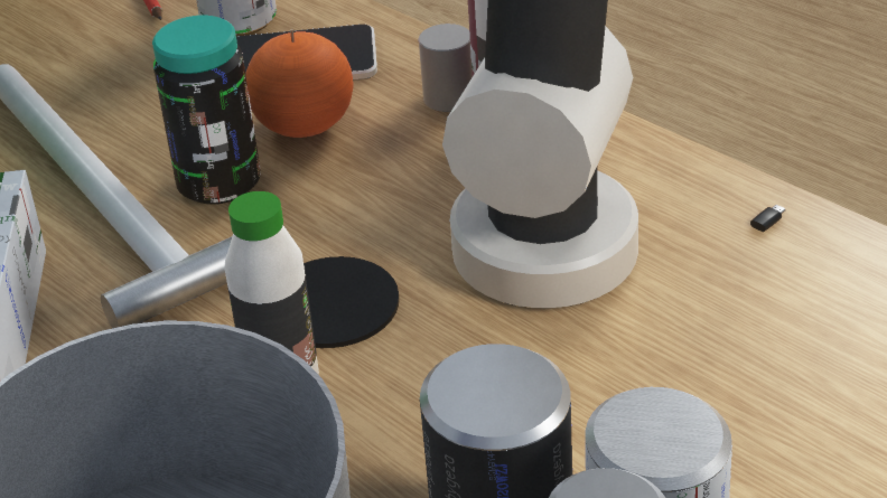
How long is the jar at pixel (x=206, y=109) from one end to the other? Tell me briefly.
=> Roughly 5.3 in at its longest.
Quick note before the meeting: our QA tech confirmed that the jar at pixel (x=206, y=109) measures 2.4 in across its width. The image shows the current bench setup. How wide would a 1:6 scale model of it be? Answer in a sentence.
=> That would be 0.4 in.
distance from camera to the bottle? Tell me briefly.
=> 35.2 in from the camera.
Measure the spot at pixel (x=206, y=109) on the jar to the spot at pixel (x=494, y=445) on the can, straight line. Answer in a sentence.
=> I get 15.7 in.
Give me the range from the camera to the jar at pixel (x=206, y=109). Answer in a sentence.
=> The depth is 42.2 in.
